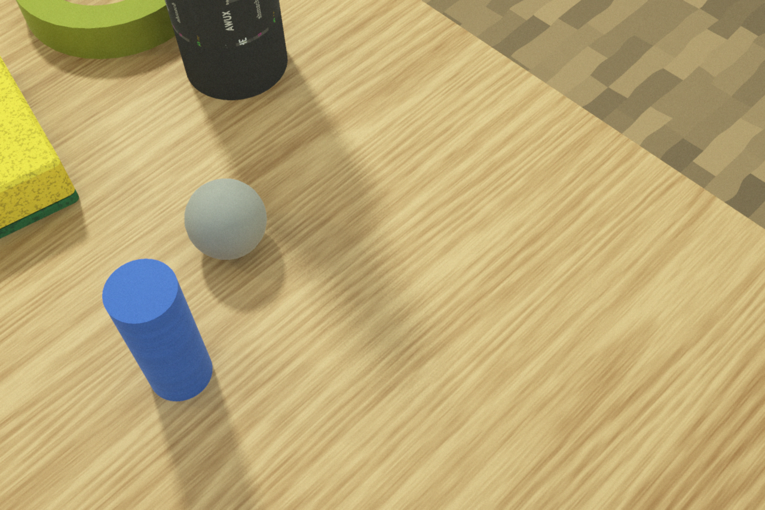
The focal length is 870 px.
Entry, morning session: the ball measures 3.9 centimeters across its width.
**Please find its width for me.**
3.9 centimeters

